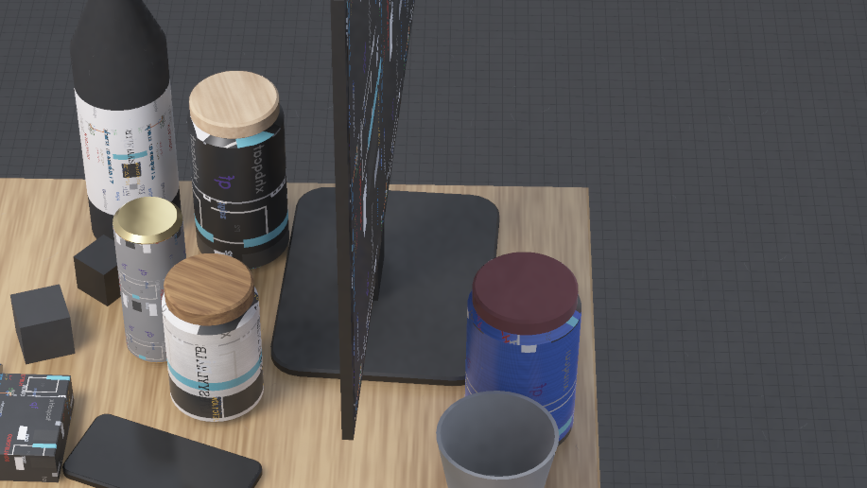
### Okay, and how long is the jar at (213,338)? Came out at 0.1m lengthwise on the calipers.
0.1m

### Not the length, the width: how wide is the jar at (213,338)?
0.05m

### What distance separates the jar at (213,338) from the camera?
1.34m

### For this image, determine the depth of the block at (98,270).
1.45m

